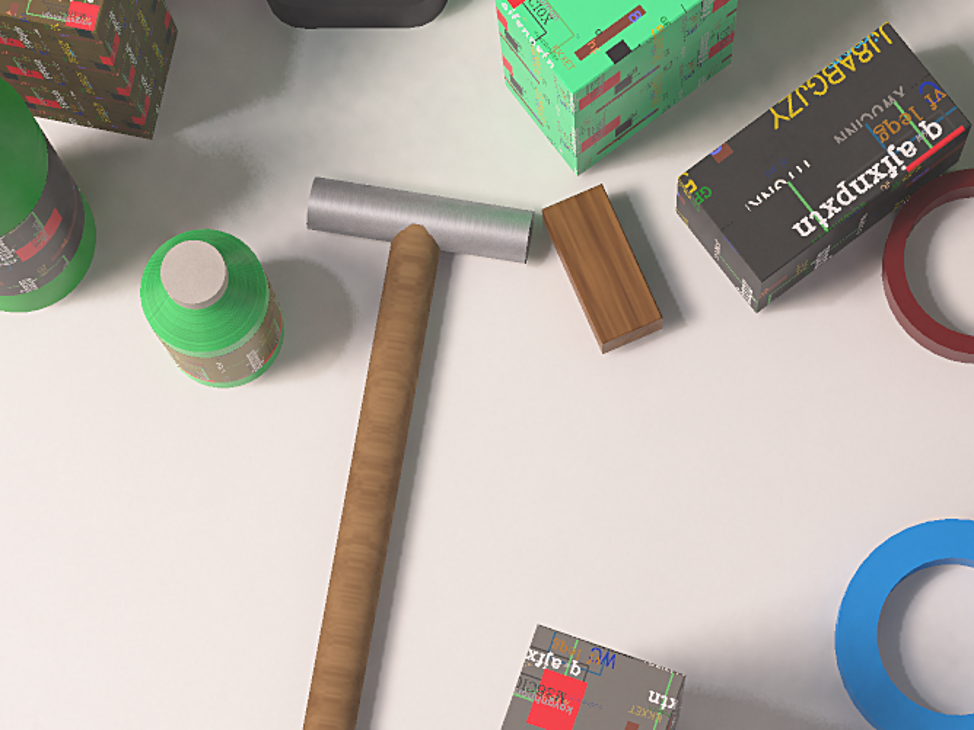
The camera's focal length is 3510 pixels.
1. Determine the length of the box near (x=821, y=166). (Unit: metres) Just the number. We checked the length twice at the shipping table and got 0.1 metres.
0.1
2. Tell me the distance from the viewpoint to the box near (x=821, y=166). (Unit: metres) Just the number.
1.23
